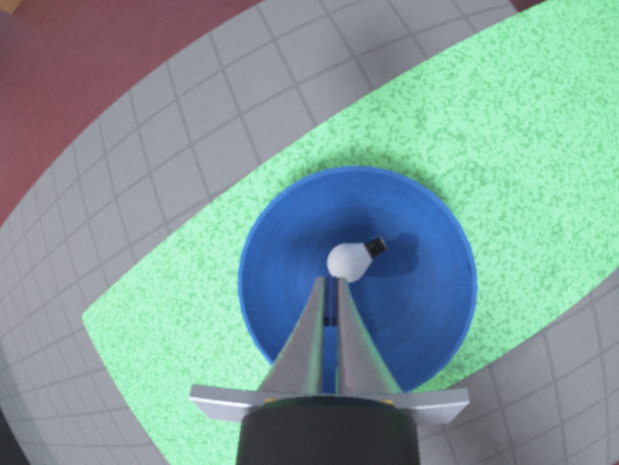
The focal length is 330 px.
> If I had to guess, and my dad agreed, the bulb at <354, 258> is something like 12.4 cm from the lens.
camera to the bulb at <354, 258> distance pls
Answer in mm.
192 mm
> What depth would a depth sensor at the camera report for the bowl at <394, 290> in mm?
209 mm
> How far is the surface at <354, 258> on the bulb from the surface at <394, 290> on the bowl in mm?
41 mm
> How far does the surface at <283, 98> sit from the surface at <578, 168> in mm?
226 mm
